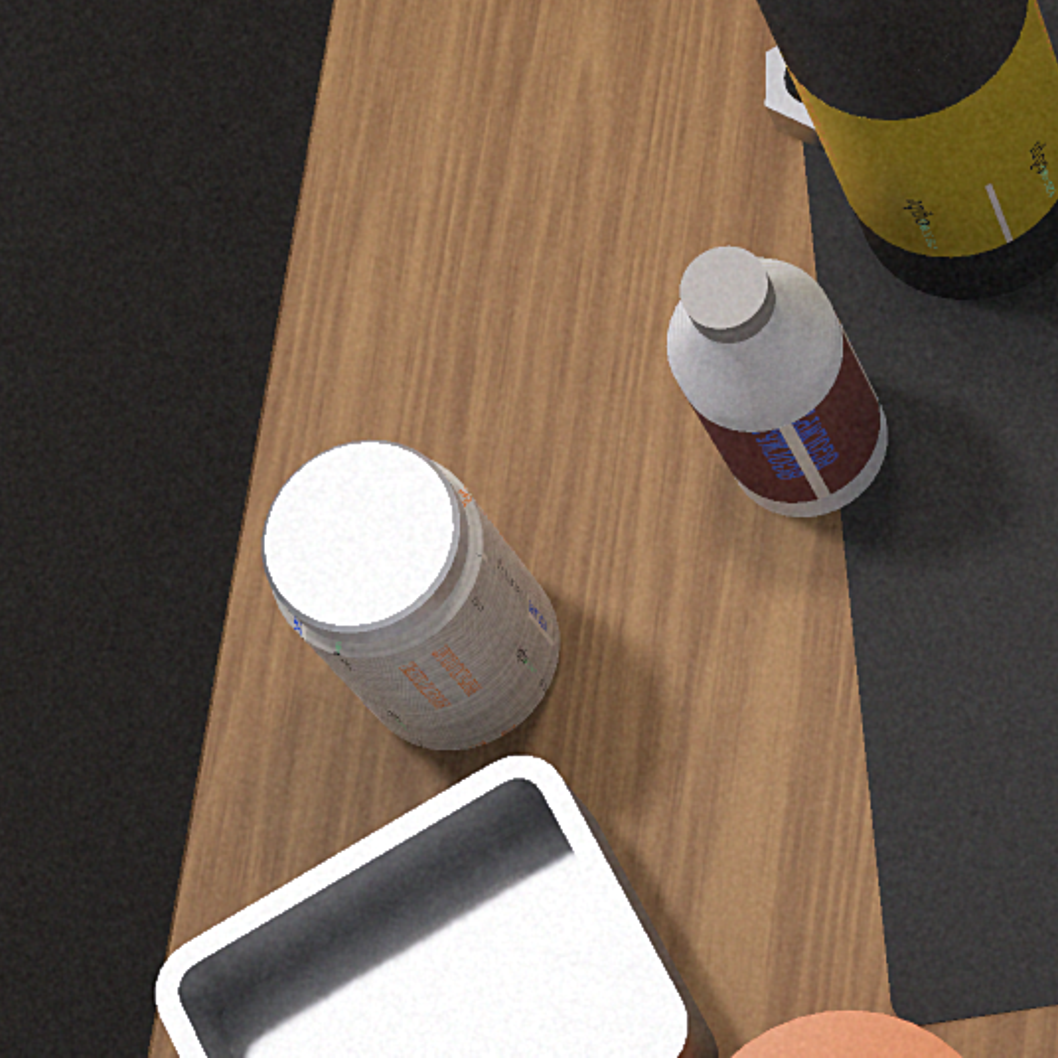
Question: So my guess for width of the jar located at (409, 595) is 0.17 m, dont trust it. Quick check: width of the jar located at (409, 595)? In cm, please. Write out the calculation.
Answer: Distance from the camera ≈ 148.8 cm
Endpoints: (331, 669), (488, 521)
Size in the image = √((488 − 331)² + (669 − 521)²) = 216 px
Focal length ≈ 4420 px
True size = distance from the camera × size in the image ÷ focal length = 148.8 × 216 ÷ 4420 = 7.3 cm
